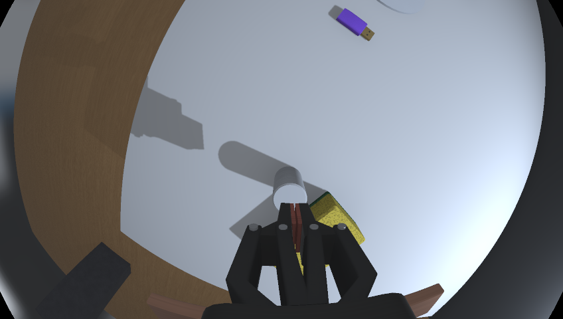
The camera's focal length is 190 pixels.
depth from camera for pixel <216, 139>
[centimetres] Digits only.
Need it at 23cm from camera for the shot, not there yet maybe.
20
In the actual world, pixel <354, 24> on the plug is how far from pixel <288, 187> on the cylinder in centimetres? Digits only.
18
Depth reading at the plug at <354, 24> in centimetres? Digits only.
15
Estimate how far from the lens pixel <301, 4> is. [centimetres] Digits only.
16
